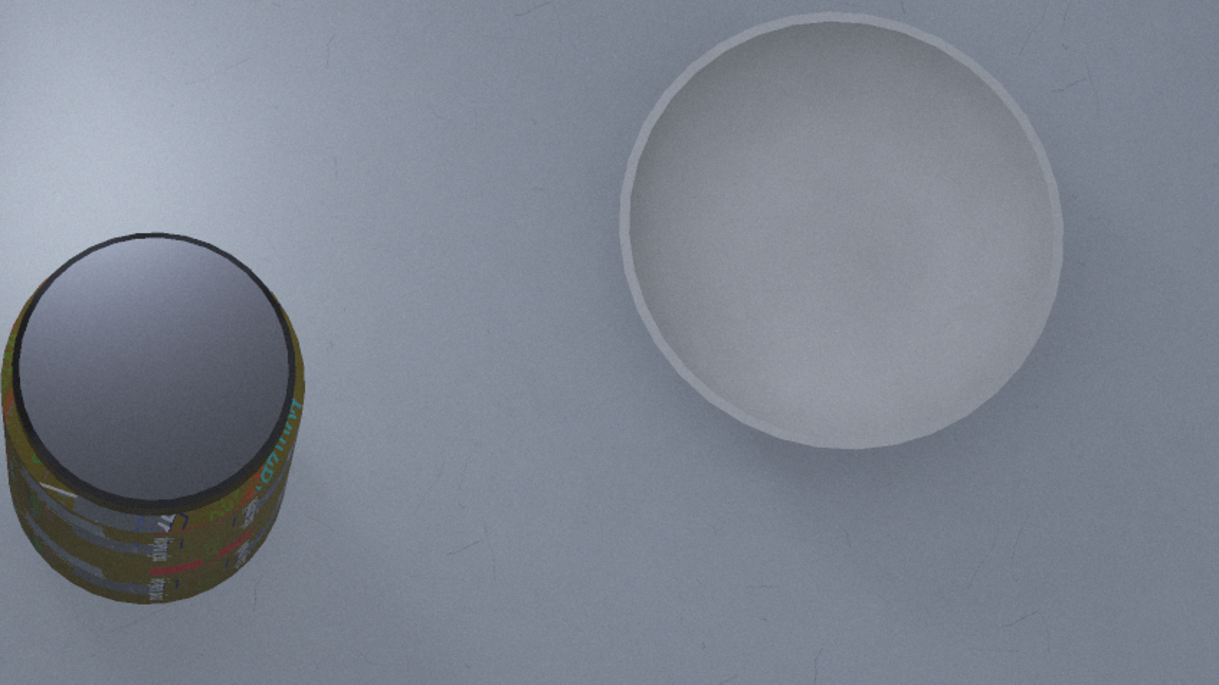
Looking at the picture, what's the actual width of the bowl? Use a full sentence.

The bowl measures 13 cm across.

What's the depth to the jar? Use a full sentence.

The jar is at a depth of 125 cm.

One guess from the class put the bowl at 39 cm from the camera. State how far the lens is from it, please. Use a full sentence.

The bowl is at a depth of 143 cm.

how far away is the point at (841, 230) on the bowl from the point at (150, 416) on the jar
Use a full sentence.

Measured in 3D, the distance from the point at (150, 416) on the jar to the point at (841, 230) on the bowl is 27 cm.

